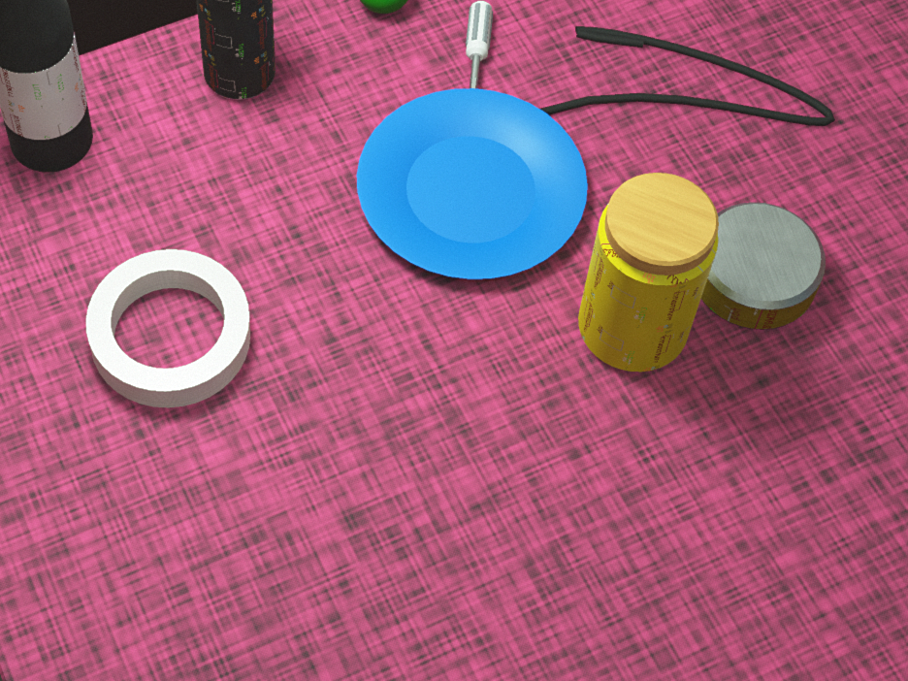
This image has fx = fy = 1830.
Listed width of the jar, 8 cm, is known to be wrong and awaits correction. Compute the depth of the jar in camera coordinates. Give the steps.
Physical size ≈ 7.2 cm
Opposite edges: (591, 253), (703, 290)
Apparent size = √((703 - 591)² + (290 - 253)²) = 118 px
Depth = focal length × physical size / apparent size = 1830 × 7.2 / 118 = 111.7 cm
